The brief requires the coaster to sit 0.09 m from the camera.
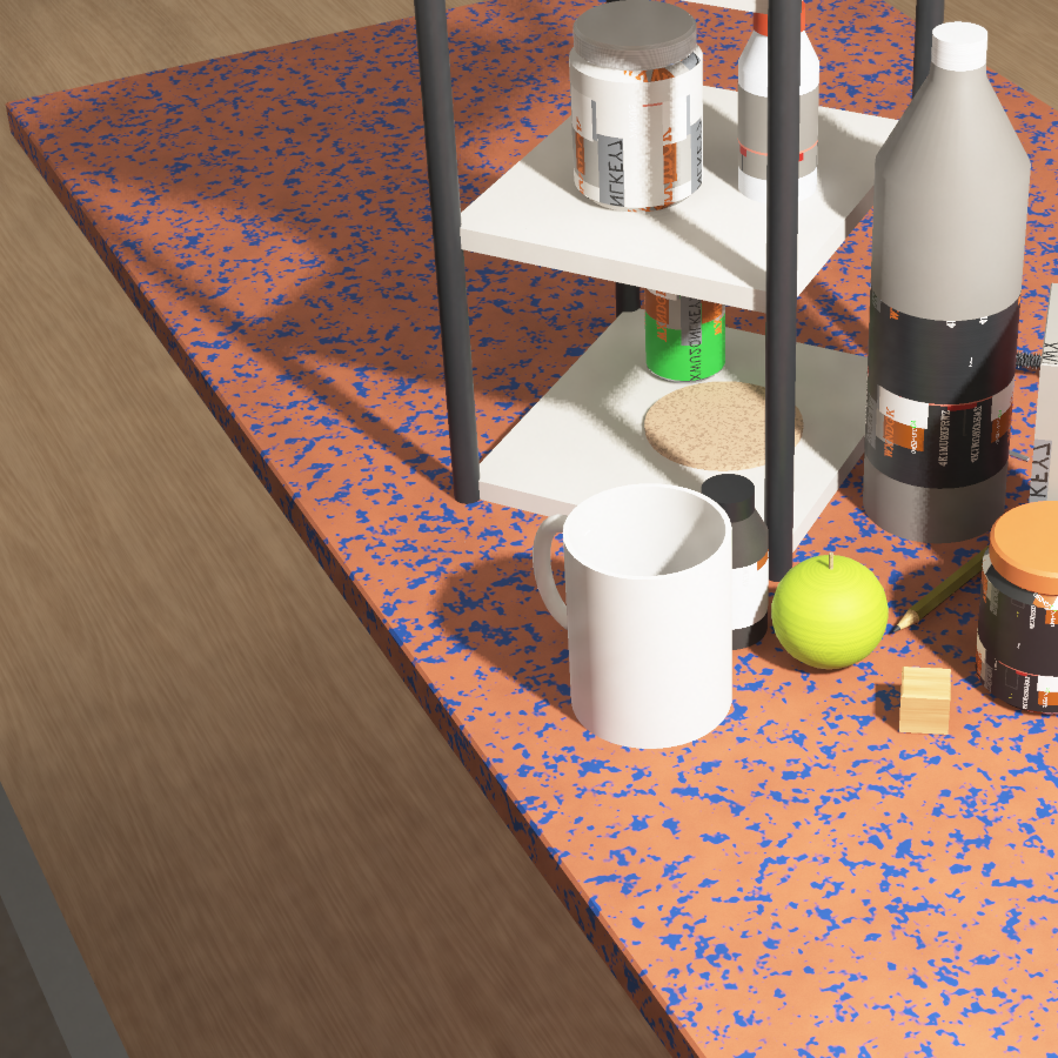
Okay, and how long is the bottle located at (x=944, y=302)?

That's around 0.32 m.

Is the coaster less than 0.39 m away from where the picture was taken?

No.

